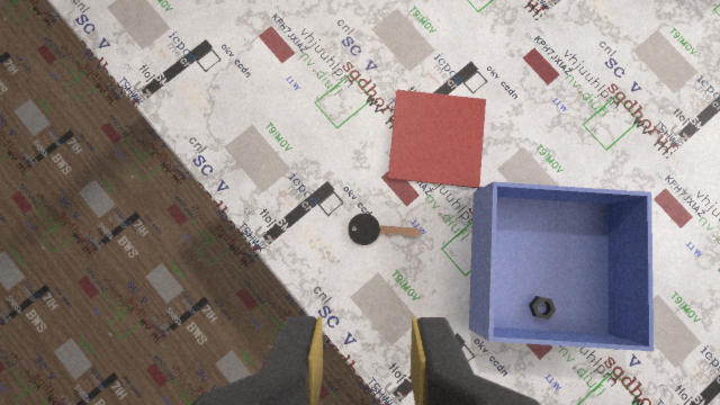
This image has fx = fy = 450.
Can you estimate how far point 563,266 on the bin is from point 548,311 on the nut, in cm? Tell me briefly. Straight line: 3.9 centimeters.
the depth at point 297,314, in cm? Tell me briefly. Around 96.8 centimeters.
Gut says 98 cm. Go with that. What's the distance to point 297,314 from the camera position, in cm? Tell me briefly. Estimated at 96.8 centimeters.
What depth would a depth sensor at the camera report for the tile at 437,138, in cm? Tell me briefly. The depth is 37.6 centimeters.
